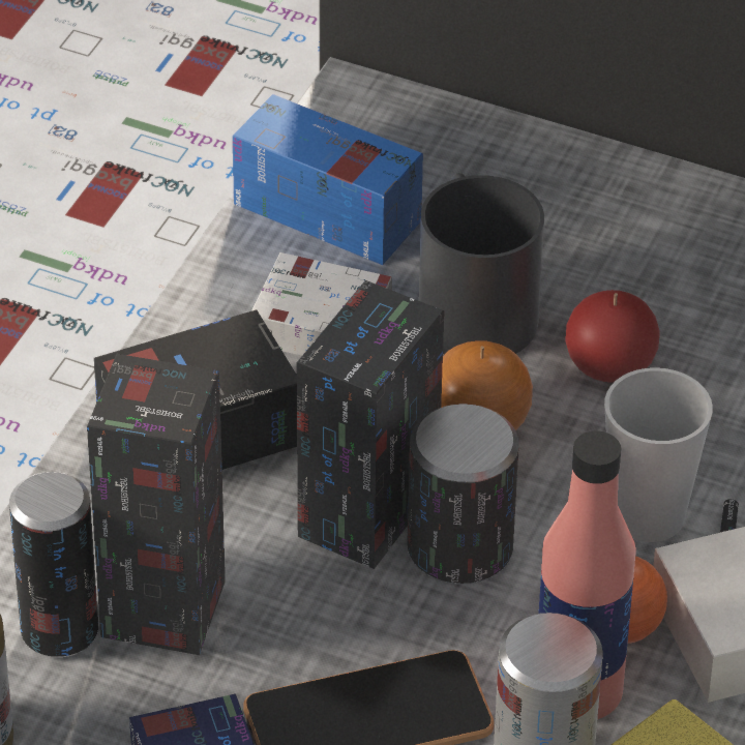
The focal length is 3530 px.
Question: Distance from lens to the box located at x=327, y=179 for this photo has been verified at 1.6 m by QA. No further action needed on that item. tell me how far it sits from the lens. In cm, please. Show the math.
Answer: Distance from the camera = 160.0 cm (from the question)
So the depth is 160.0 cm.
